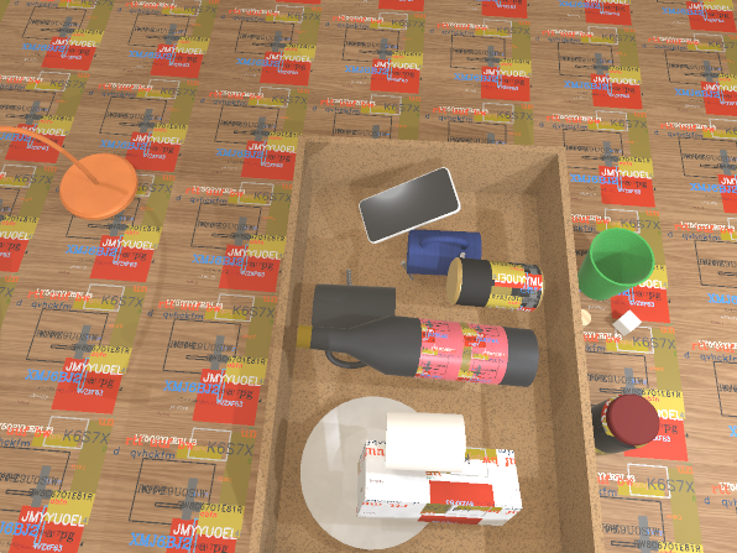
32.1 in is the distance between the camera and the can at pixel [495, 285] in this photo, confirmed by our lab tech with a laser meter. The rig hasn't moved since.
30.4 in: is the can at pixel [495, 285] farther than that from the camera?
yes

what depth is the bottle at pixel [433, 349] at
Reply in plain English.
The depth is 29.3 in.

